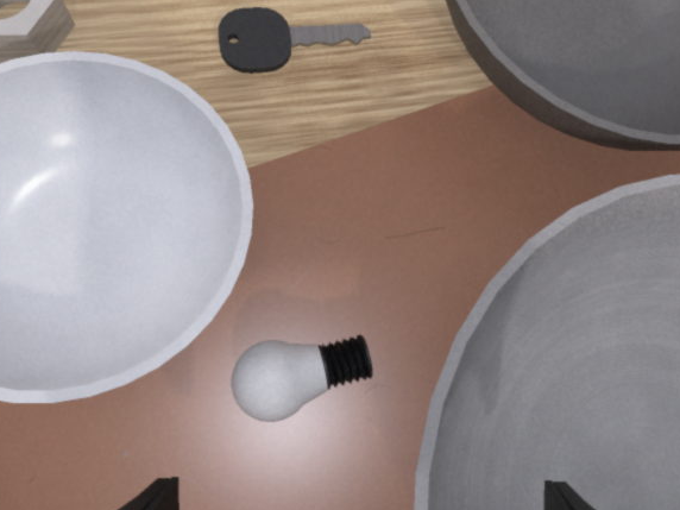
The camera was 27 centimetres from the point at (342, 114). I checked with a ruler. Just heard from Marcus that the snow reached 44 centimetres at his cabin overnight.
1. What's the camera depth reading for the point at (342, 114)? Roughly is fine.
27 centimetres
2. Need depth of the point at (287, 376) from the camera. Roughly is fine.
Approximately 21 centimetres
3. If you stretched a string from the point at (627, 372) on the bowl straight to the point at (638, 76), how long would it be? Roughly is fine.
Approximately 15 centimetres
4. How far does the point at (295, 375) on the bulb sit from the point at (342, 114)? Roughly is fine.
Approximately 12 centimetres
